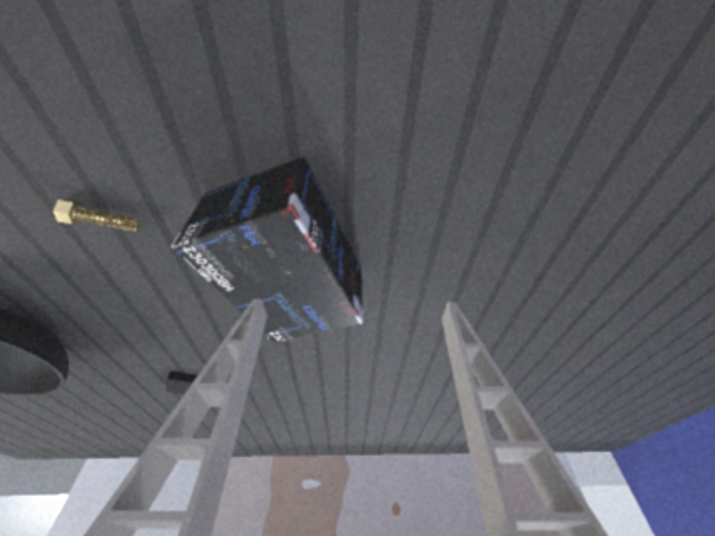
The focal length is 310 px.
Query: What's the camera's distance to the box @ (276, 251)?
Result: Looks like 6 inches.
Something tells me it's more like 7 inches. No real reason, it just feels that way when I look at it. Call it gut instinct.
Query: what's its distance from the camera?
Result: Depth: 6 inches.
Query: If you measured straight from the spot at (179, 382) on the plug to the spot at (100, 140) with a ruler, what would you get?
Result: 11 inches
